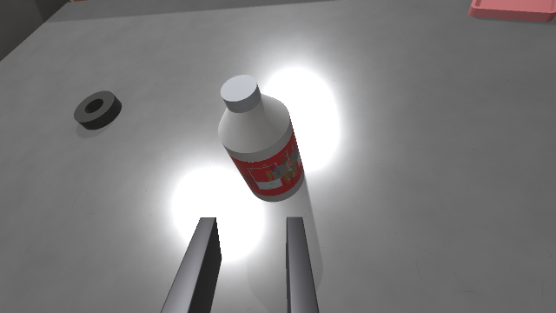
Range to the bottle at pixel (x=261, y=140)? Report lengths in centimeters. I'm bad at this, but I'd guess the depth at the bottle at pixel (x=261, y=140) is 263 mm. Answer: 23.6 centimetres.
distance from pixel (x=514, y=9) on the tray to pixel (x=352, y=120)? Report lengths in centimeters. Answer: 27.9 centimetres.
